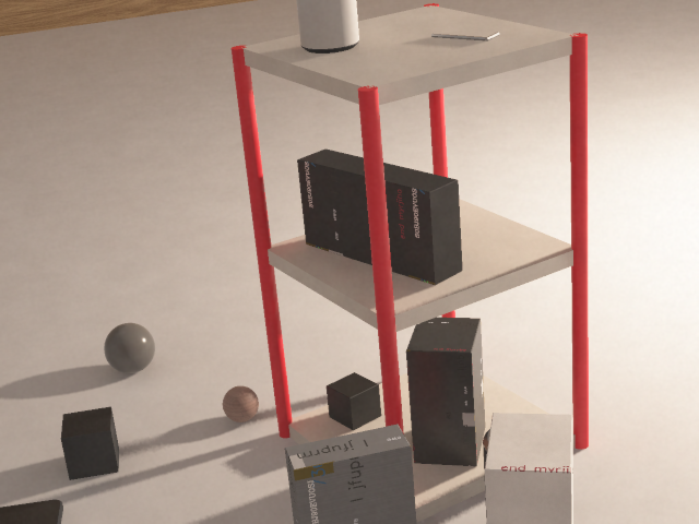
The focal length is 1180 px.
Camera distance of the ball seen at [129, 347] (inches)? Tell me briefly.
Somewhere near 54.7 in.
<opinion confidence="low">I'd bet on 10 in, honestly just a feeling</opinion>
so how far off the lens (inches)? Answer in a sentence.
The ball seen at [129, 347] sits about 54.7 in away.
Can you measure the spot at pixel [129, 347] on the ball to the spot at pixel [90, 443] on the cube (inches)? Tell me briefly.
Around 7.9 in.
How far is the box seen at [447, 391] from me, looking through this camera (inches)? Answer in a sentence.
It's 44.2 in away.
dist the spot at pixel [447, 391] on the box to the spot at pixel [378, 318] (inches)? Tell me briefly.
About 6.2 in, straight-line.
